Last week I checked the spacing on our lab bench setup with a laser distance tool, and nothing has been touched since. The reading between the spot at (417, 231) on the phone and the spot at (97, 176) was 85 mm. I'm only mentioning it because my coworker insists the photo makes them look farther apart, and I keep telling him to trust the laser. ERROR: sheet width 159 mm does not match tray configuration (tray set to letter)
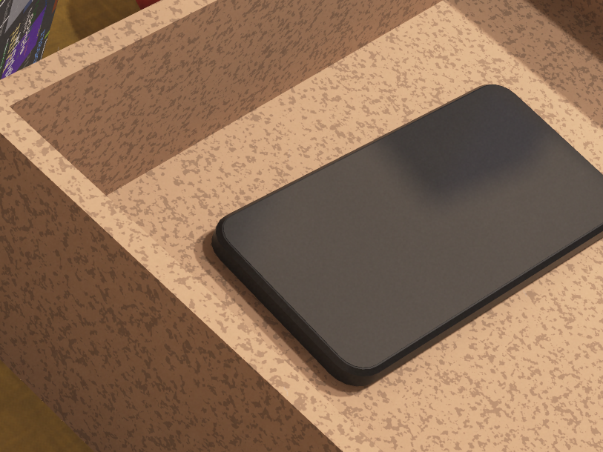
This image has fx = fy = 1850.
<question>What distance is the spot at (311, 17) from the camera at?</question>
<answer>around 483 mm</answer>
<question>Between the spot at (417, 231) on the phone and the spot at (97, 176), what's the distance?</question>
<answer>85 mm</answer>
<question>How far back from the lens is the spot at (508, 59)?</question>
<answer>around 545 mm</answer>
